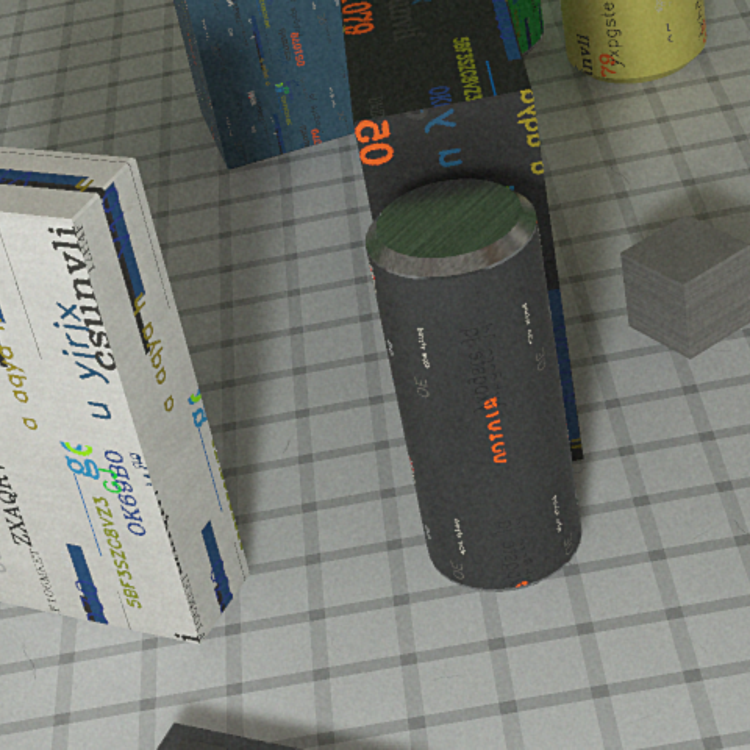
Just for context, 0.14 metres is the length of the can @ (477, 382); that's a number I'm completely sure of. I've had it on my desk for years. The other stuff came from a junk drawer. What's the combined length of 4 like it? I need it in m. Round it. 0.56
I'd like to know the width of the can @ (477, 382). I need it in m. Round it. 0.05
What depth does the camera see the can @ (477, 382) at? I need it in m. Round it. 0.61
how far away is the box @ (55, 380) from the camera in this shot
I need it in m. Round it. 0.62
